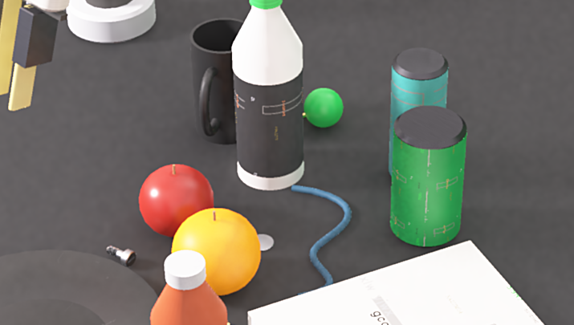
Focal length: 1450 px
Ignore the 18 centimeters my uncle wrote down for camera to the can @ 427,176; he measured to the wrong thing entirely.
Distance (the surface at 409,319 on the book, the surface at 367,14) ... 54 centimeters.
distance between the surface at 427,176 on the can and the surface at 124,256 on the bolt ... 29 centimeters.
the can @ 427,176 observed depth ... 130 centimeters.
